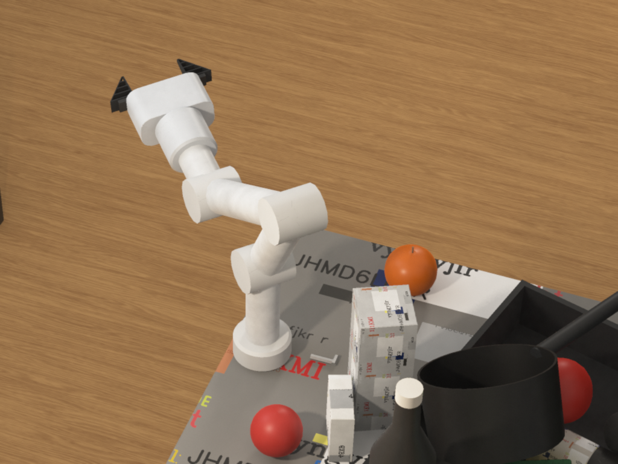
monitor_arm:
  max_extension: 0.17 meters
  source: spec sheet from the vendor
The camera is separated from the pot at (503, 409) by 2.15 meters.
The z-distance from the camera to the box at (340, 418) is 2.28 meters.
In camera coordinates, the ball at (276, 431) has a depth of 2.3 meters.
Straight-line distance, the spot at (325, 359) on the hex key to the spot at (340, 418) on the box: 0.19 meters.
